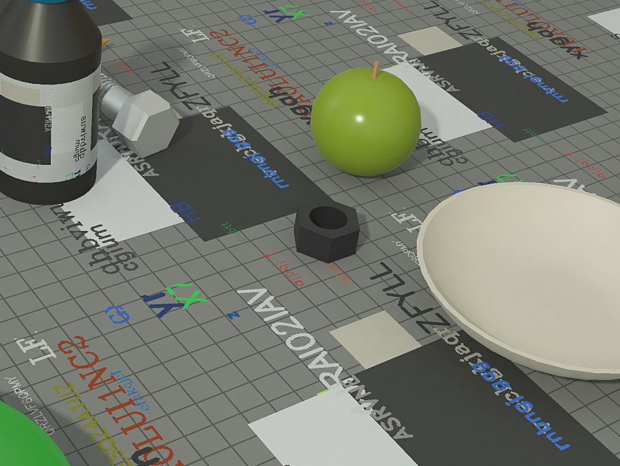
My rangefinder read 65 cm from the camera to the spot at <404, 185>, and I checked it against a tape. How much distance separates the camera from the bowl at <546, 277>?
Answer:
59.9 cm
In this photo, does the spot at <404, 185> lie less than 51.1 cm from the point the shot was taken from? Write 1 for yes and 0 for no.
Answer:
0
